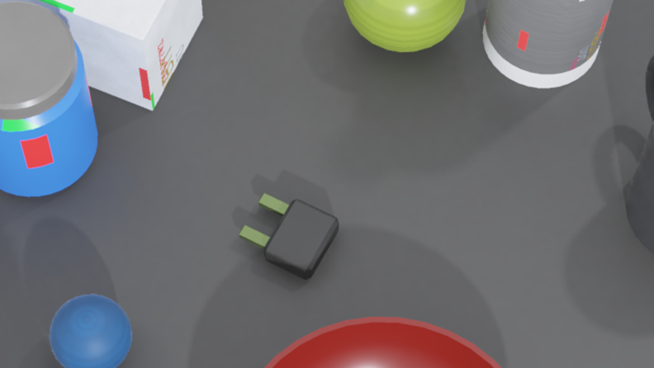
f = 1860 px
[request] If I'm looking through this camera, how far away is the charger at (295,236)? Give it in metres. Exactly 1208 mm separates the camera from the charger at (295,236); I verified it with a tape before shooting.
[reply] It's 1.208m, as stated.
